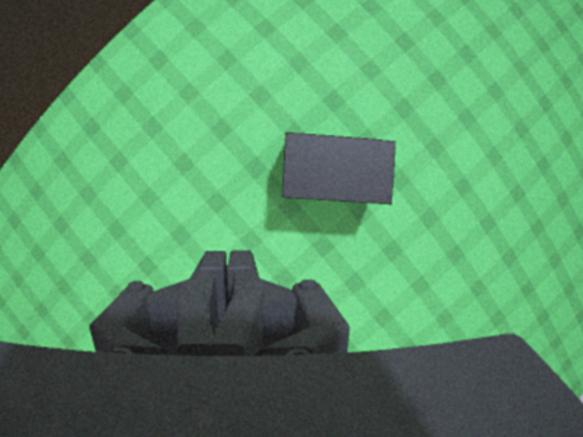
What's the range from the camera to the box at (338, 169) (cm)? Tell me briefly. The depth of the box at (338, 169) is 23.6cm.
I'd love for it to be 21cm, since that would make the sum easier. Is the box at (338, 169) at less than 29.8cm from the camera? yes
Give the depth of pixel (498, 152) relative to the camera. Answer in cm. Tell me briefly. The distance from the camera to pixel (498, 152) is 30.1cm.
